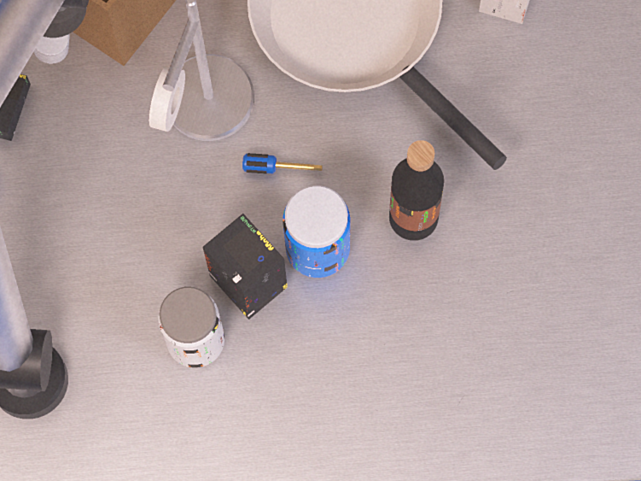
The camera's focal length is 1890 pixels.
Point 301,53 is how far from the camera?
Roughly 7.7 ft.
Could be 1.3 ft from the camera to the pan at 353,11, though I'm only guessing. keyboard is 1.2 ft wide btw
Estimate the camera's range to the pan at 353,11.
Roughly 7.8 ft.
